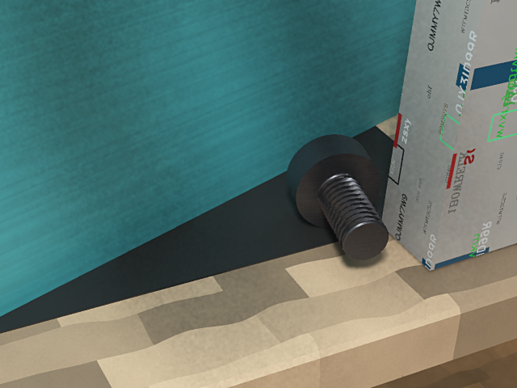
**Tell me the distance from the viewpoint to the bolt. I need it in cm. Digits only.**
40

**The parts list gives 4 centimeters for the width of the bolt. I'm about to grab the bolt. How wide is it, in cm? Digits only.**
4

